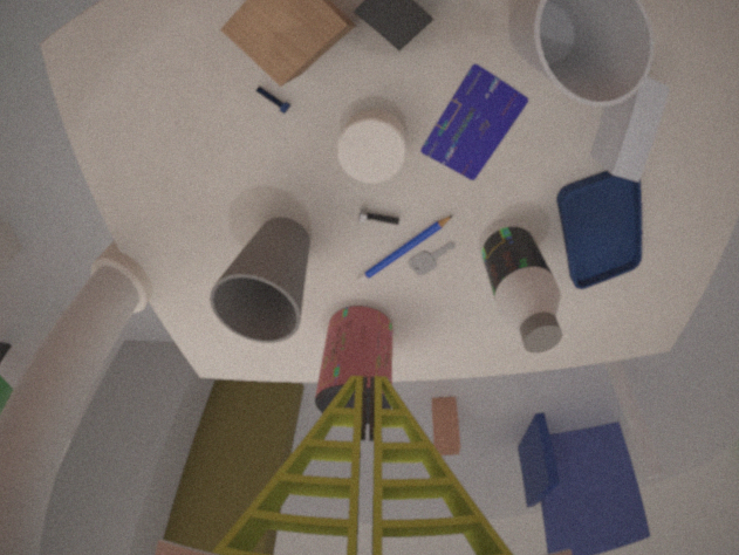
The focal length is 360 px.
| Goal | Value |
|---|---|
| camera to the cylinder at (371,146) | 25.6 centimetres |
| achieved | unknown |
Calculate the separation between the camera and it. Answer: about 24.2 centimetres
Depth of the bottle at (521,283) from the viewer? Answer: about 24.4 centimetres
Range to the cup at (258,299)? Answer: about 31.1 centimetres
